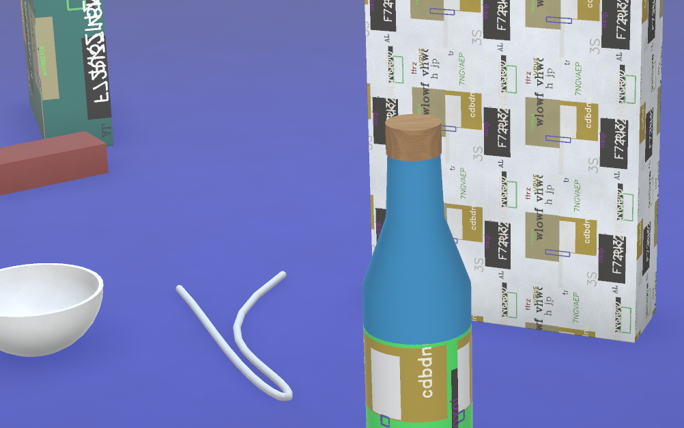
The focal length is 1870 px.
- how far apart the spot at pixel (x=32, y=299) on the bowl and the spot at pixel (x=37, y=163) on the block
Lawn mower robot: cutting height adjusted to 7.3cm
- ~30.6cm
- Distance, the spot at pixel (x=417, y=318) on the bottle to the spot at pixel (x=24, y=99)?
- ~97.9cm
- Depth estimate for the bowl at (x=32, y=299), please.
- ~134.3cm
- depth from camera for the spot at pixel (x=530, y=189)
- ~127.3cm
